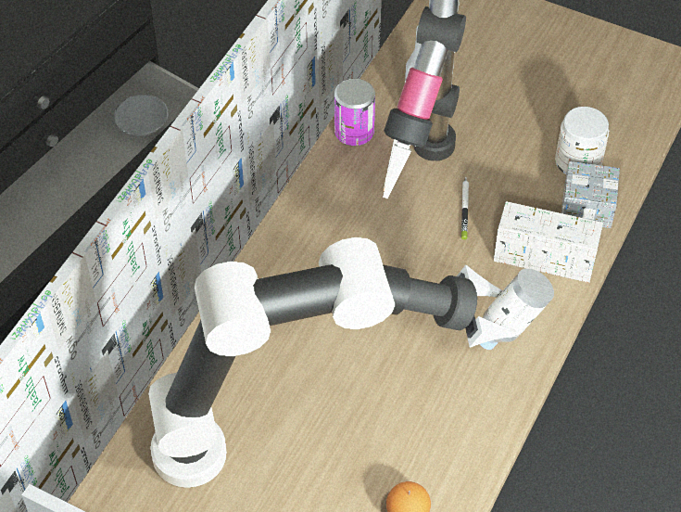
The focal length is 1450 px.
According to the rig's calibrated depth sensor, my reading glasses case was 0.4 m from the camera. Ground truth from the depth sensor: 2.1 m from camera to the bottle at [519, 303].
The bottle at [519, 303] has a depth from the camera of 2.1 m.
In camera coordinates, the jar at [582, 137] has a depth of 2.5 m.
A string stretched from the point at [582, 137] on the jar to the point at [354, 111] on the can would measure 0.4 m.
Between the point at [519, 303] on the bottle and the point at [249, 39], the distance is 0.8 m.
